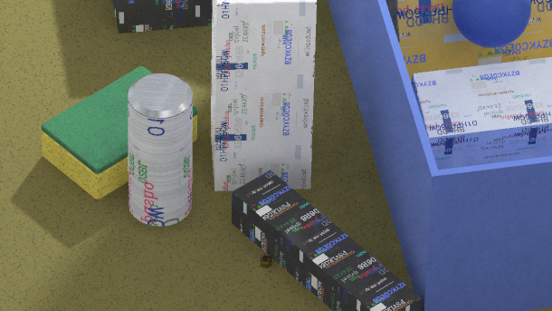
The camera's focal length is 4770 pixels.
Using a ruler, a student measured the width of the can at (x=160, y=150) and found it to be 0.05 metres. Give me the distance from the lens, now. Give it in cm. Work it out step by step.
Physical span ≈ 5.0 cm (your figure)
Edges: (128, 150), (192, 150)
Span in the image = 192 − 128 = 64 px
Depth = focal length × physical span ÷ span in the image = 4770 × 5.0 ÷ 64 = 372.7 cm
